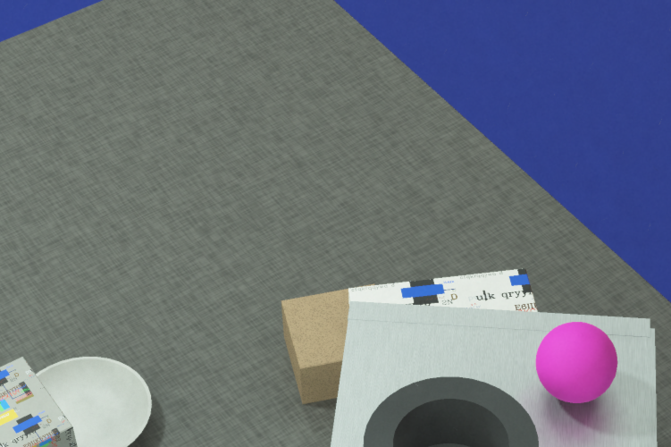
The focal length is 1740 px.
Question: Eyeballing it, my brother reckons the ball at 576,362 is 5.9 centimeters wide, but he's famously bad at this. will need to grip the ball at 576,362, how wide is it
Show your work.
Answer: Distance from the camera ≈ 119.3 cm
Endpoints: (535, 362), (616, 362)
Apparent size = 616 - 535 = 81 px
Real size = distance from the camera * apparent size / focal length = 119.3 * 81 / 1740 = 5.6 cm
